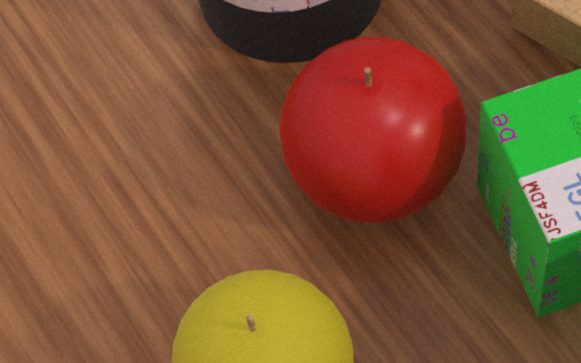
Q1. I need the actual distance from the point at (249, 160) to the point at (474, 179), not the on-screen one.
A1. 0.098 m.

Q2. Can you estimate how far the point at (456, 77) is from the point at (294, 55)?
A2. 0.073 m.

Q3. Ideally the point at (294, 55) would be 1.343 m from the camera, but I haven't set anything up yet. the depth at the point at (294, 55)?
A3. 0.63 m.

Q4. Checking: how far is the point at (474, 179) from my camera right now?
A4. 0.598 m.

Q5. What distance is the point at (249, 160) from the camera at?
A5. 0.613 m.

